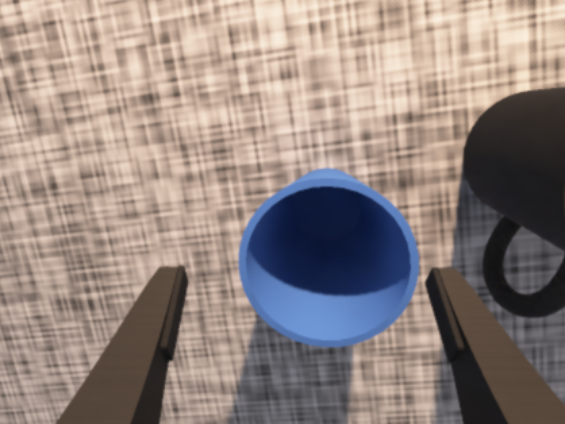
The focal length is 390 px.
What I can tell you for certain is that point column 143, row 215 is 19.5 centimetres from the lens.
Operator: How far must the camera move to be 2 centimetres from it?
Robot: 17.5 centimetres.
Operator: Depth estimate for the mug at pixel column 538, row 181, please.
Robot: 11 centimetres.
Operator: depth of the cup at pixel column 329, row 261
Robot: 16.5 centimetres.
